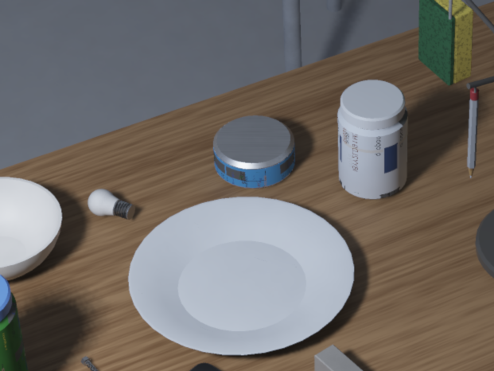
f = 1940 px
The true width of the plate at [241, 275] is 22cm.
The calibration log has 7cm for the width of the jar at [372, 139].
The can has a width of 9cm.
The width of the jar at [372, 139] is 7cm.
